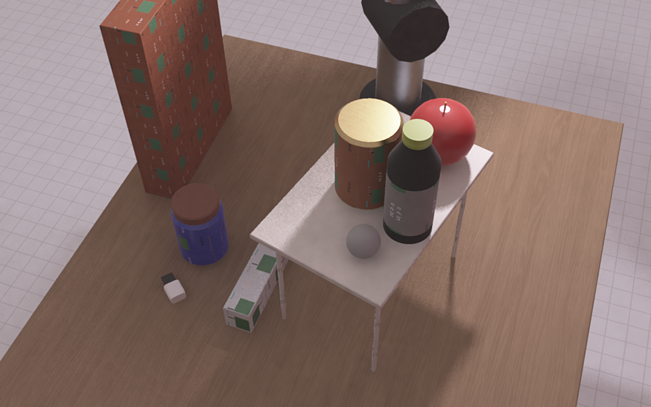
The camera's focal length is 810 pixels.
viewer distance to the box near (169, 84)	105.9 cm
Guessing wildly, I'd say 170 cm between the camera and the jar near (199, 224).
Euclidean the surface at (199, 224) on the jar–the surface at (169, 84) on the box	18.9 cm
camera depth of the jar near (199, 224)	104 cm
